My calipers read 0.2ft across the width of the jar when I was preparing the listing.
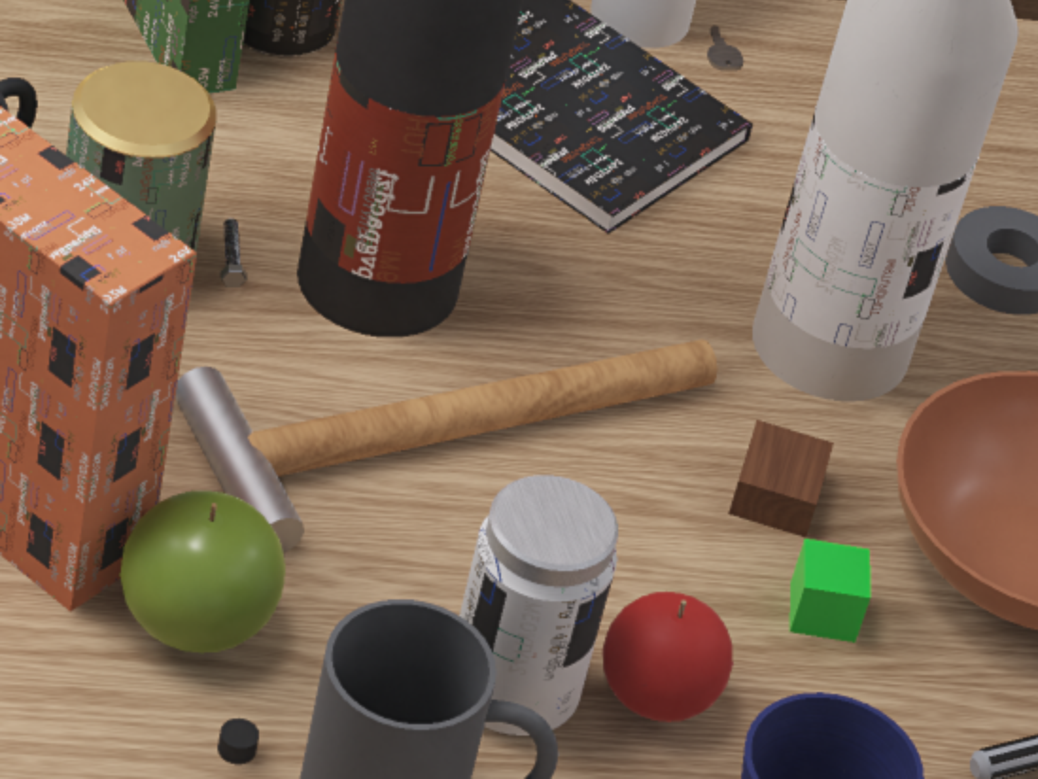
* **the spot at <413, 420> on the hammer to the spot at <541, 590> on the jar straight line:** 0.7ft
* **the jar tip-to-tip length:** 0.3ft
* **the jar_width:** 0.2ft
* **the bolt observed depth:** 6.3ft
